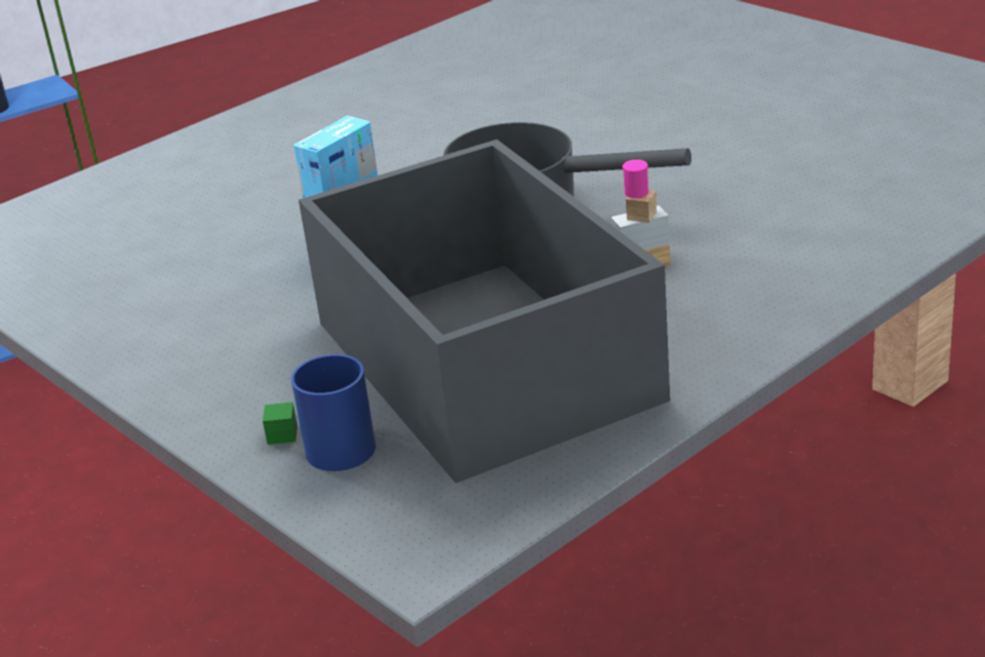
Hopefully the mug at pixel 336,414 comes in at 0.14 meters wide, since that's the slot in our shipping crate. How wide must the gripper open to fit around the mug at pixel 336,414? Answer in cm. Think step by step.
Depth: about 162.2 cm
Edges: (299, 418), (369, 406)
Span in the image = sqrt((369 - 299)^2 + (418 - 406)^2) = 71 px
Focal length: about 1560 px
True span = depth * span in the image / focal length = 162.2 * 71 / 1560 = 7.4 cm
